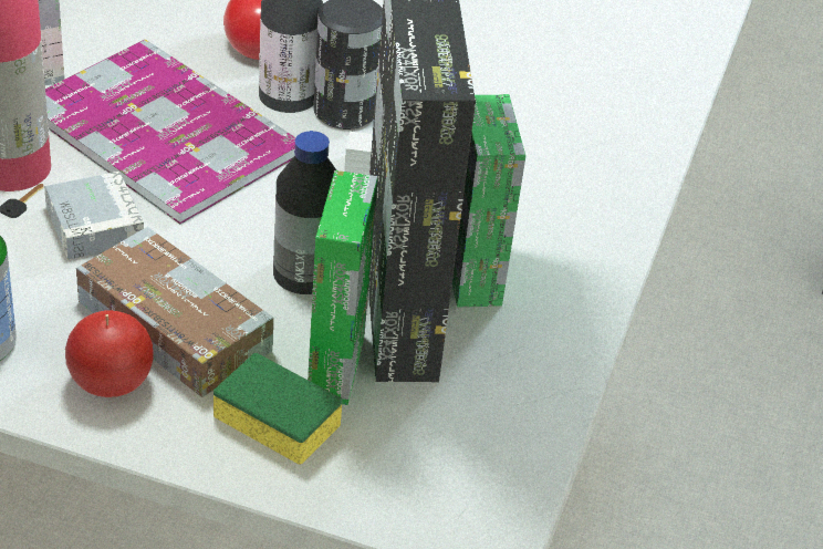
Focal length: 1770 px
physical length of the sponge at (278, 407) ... 0.1 meters.
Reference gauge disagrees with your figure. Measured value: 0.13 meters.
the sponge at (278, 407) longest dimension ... 0.13 meters.
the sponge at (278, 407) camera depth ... 1.93 meters.
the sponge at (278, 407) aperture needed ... 0.09 meters.
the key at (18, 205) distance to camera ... 2.22 meters.
